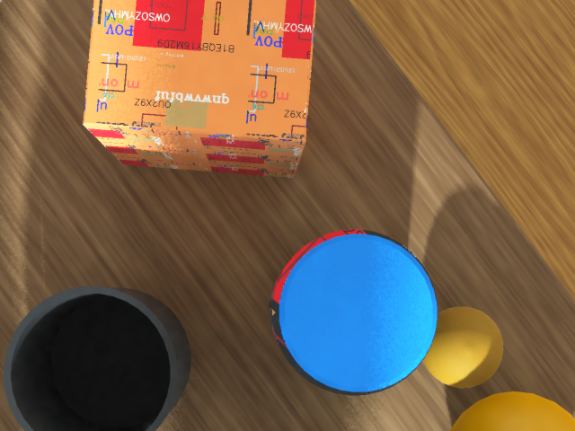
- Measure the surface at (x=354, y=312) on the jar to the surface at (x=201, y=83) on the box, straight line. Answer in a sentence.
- Measured in 3D, the distance from the surface at (x=354, y=312) on the jar to the surface at (x=201, y=83) on the box is 108 millimetres.
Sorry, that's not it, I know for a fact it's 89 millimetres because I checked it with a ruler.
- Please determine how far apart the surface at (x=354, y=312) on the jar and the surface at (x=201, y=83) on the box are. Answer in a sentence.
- In the real scene, the surface at (x=354, y=312) on the jar and the surface at (x=201, y=83) on the box are separated by 89 millimetres, point to point.
